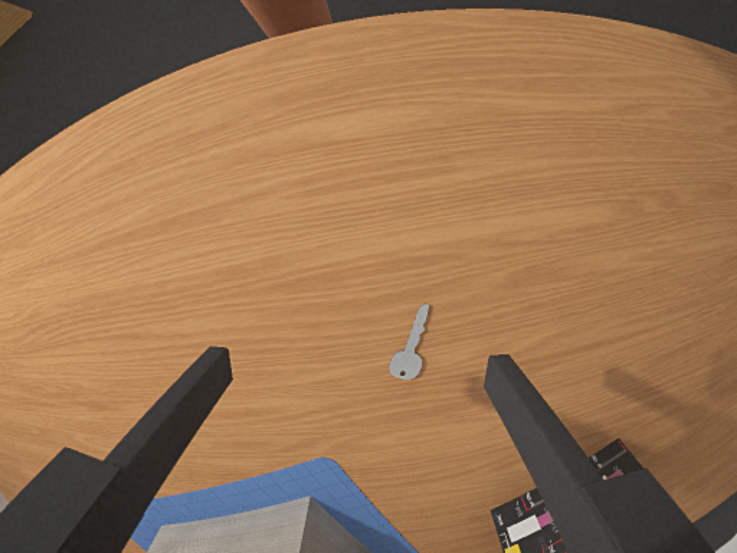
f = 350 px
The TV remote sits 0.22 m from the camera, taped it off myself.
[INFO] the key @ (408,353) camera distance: 0.215 m
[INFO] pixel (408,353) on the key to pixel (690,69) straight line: 0.32 m
